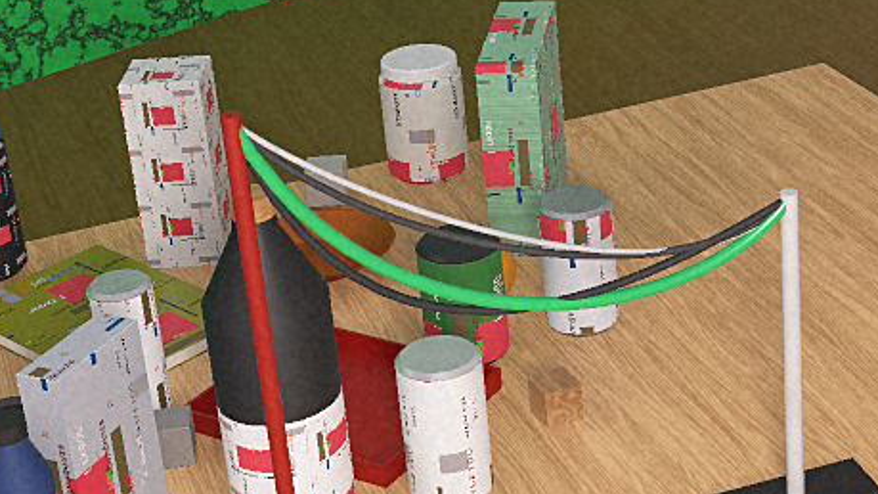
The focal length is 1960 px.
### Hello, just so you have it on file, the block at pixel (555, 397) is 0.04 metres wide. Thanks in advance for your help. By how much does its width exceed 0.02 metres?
0.02 metres

